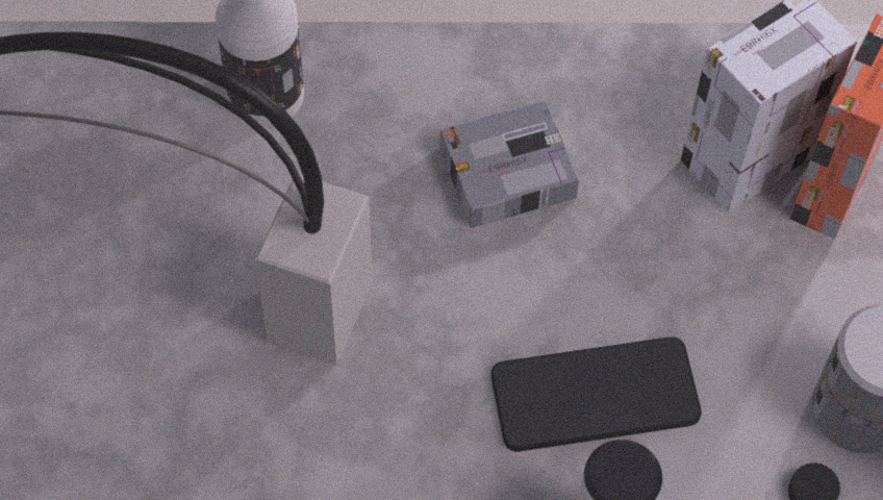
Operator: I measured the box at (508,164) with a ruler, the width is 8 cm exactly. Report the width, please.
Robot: 8 cm
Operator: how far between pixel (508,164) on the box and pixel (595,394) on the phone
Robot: 17 cm
